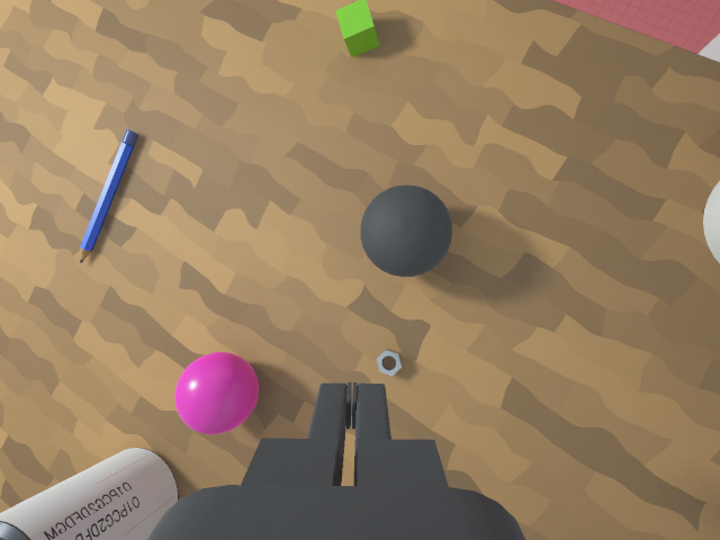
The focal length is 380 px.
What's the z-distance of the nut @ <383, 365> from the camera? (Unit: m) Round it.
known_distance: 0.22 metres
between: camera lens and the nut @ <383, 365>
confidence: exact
0.22 metres.
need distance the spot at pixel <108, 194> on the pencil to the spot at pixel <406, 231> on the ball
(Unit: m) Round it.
0.22 metres.
